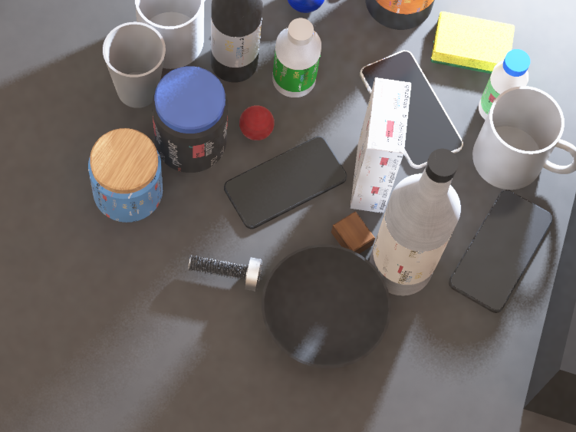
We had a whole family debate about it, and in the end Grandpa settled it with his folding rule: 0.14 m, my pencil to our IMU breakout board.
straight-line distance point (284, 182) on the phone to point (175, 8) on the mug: 0.27 m
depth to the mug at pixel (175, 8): 1.7 m
